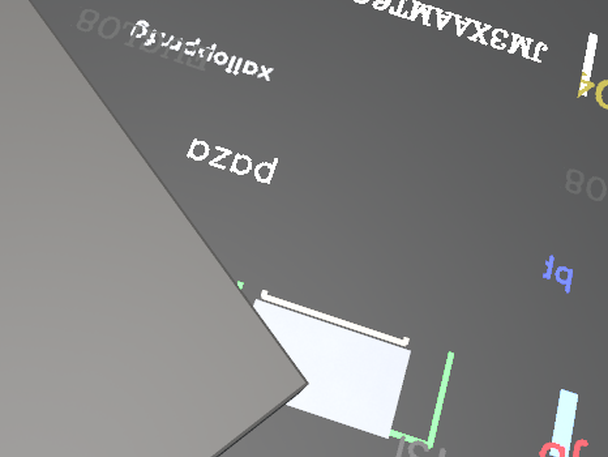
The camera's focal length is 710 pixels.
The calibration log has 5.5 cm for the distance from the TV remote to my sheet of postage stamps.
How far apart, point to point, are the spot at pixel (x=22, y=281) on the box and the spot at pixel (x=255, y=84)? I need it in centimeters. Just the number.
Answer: 11.3
